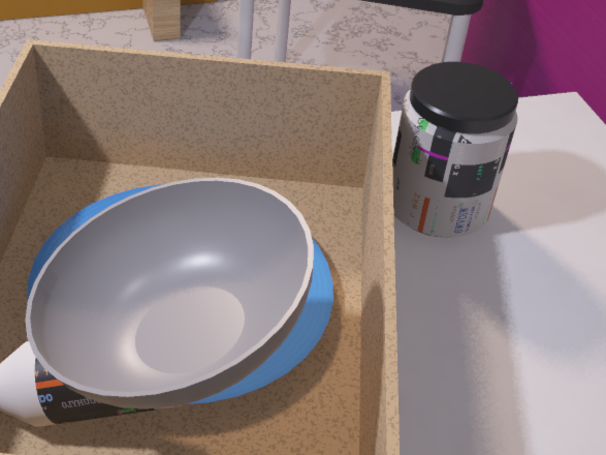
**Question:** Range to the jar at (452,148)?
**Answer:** 0.715 m

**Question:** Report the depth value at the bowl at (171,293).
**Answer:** 0.597 m

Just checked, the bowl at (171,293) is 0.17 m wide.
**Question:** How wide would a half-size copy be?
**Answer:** 0.085 m

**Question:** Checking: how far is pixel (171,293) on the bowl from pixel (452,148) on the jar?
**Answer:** 0.262 m

